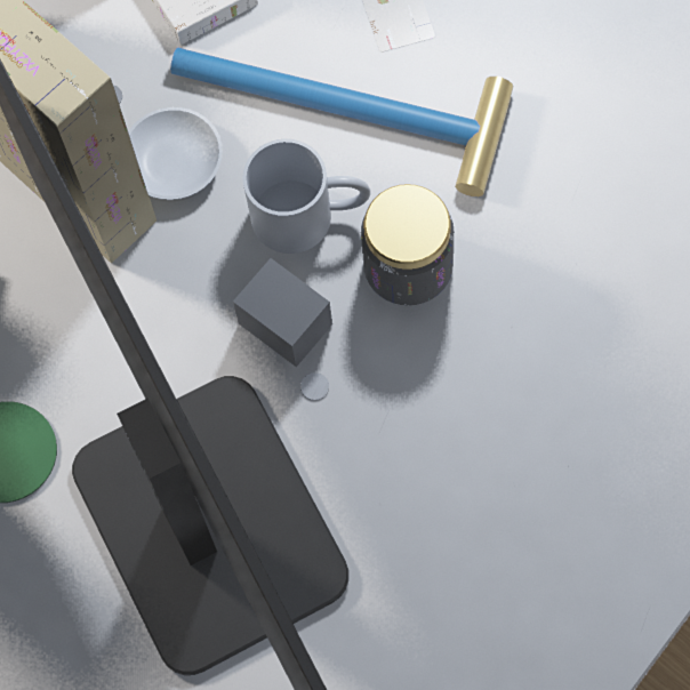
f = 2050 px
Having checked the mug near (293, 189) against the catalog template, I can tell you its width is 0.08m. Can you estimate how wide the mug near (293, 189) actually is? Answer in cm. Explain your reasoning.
True size = 8.0 cm (given)
Answer: 8.0 cm
